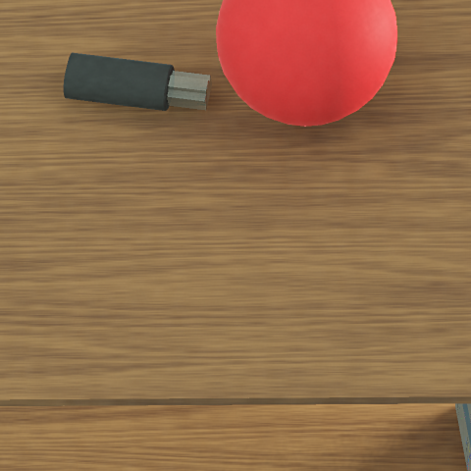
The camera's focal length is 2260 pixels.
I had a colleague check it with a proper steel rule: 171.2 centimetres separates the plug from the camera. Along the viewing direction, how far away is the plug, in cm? 171.2
